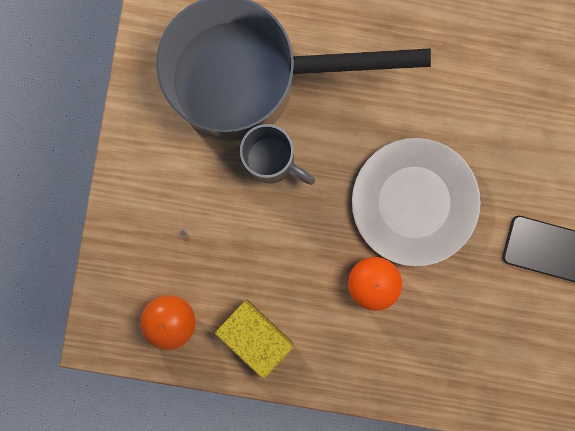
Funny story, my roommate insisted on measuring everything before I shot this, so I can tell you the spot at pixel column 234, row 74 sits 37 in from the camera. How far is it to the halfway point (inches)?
18.5 in.
